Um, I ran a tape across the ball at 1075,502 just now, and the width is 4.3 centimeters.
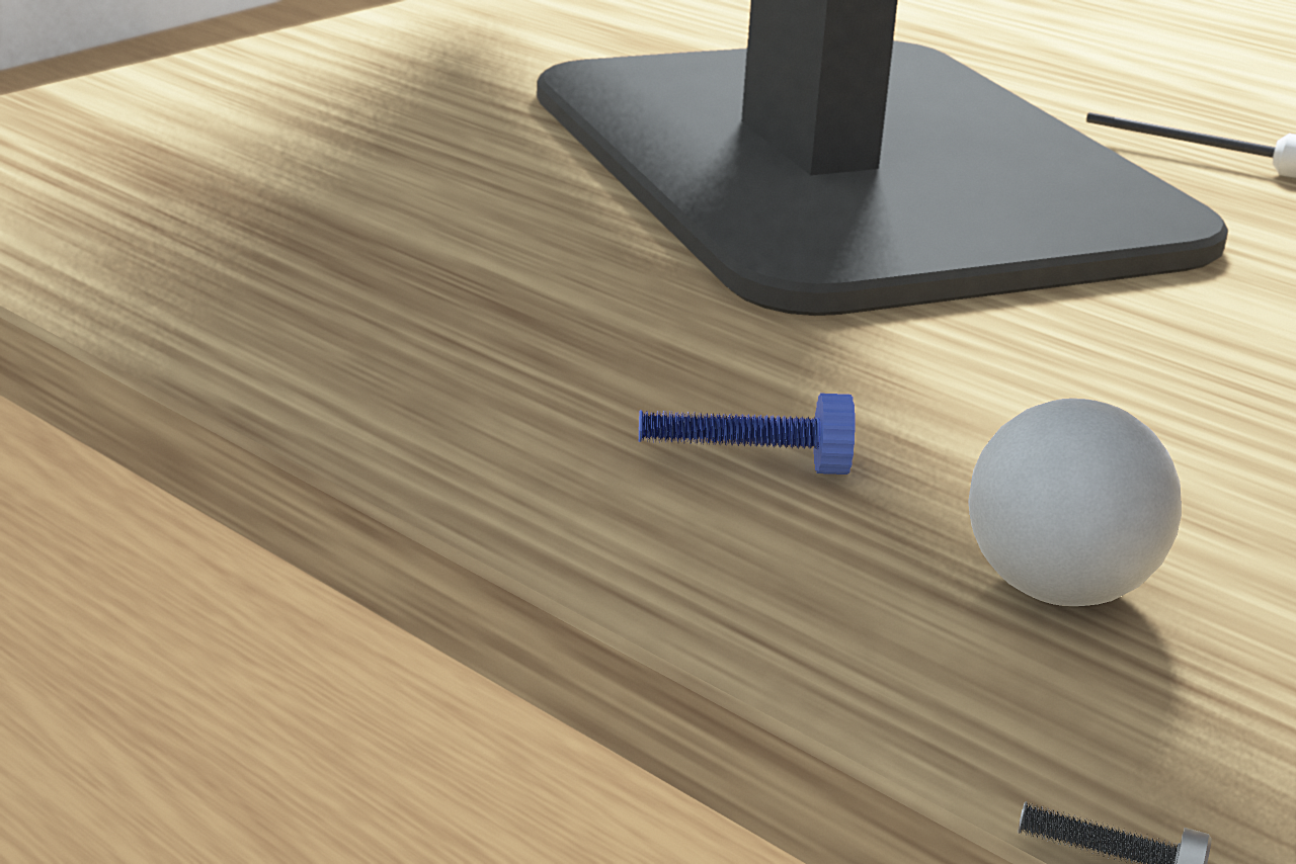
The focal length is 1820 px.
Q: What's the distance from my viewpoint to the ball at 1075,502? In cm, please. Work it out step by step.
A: Actual size = 4.3 cm (given)
Edges: (968, 502), (1181, 502)
Size in pixels = 1181 - 968 = 213 px
Distance = focal length * actual size / size in pixels = 1820 * 4.3 / 213 = 36.7 cm
